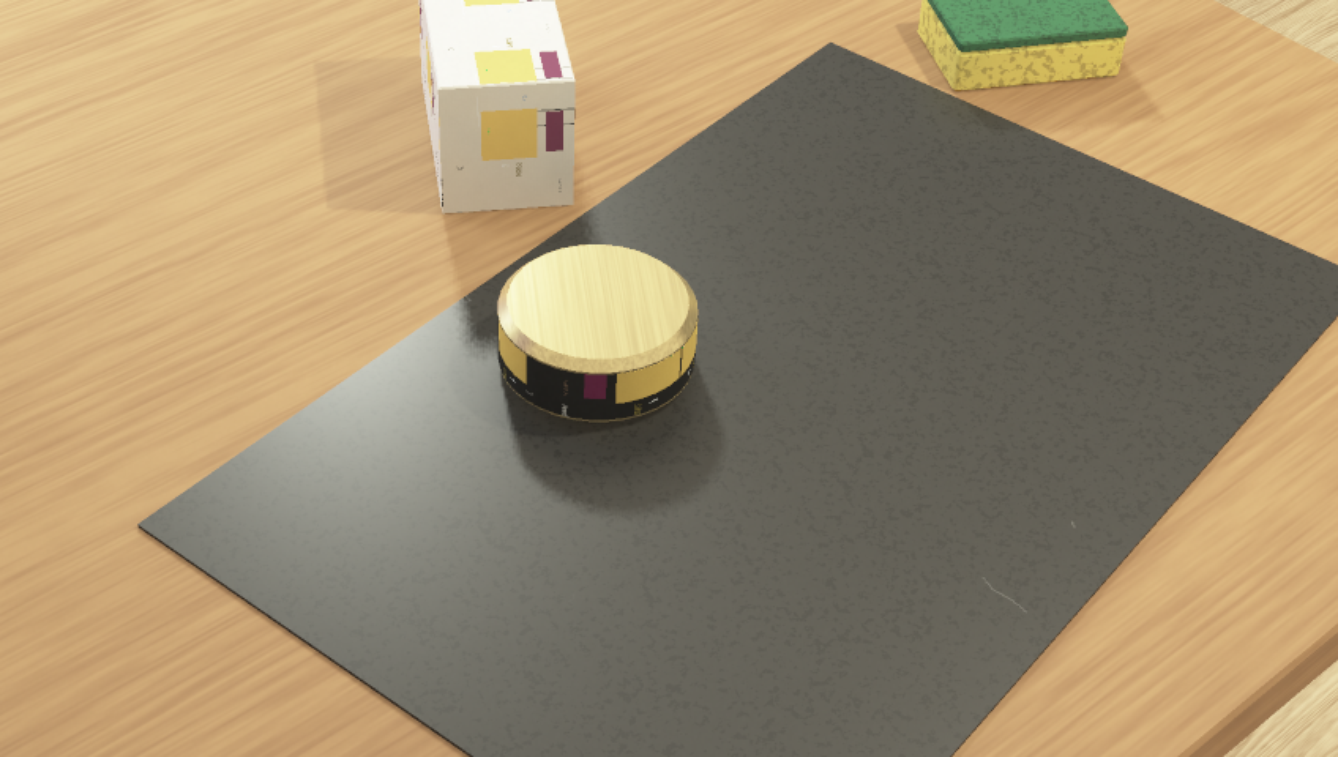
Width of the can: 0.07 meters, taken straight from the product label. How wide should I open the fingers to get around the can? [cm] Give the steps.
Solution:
Real size: about 7.0 cm, as given
No estimate is needed, so the answer is 7.0 cm.
